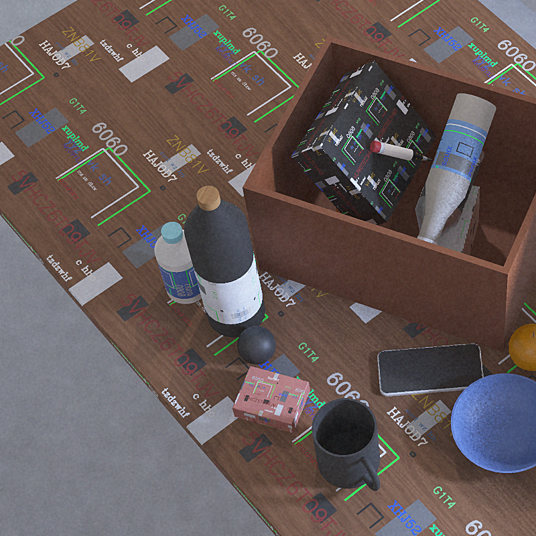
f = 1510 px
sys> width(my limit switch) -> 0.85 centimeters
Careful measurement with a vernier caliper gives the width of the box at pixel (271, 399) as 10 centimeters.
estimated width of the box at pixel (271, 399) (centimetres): 10
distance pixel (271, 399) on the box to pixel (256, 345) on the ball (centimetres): 9
